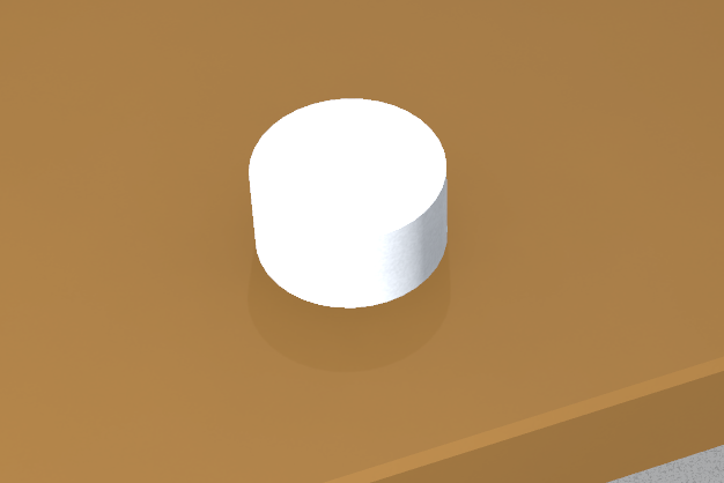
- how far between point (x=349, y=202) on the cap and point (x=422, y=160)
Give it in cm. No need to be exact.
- 2 centimeters.
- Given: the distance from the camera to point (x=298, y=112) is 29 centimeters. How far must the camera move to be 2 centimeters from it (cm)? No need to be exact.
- 27 centimeters.
